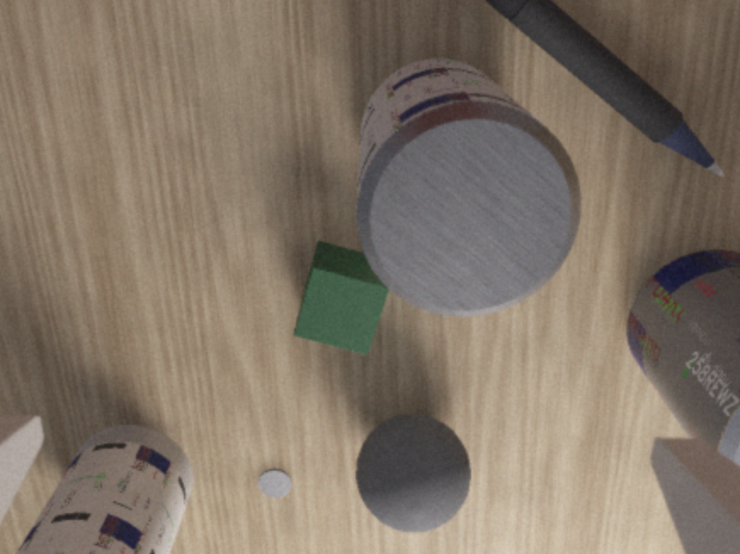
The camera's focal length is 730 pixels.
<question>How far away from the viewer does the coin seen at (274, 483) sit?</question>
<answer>Roughly 39.4 centimetres.</answer>
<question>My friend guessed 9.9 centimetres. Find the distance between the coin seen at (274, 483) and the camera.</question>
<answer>Roughly 39.4 centimetres.</answer>
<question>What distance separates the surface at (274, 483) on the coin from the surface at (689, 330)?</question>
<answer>Roughly 22.4 centimetres.</answer>
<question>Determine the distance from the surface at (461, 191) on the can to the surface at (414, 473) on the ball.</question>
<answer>Roughly 16.8 centimetres.</answer>
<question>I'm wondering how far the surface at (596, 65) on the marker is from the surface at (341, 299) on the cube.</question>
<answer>Roughly 14.3 centimetres.</answer>
